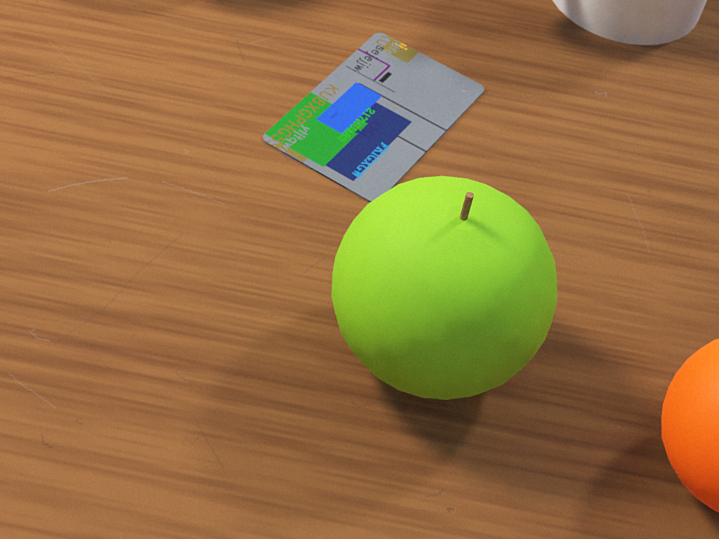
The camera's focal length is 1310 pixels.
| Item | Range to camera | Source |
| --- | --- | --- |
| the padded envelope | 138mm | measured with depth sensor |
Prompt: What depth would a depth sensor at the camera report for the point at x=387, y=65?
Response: about 543mm

